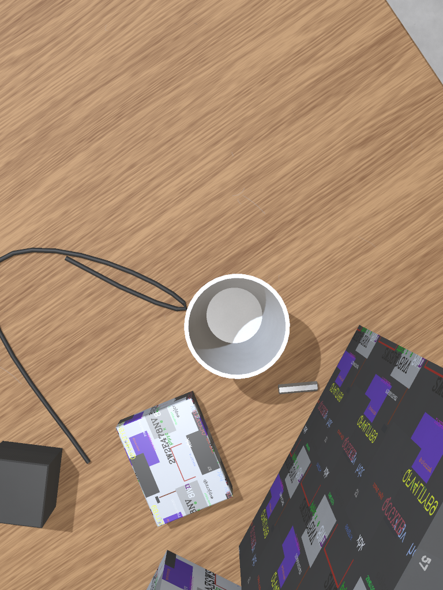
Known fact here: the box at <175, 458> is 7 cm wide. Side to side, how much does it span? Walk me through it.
Real size = 7.0 cm, as given
No estimate is needed, so the answer is 7.0 cm.
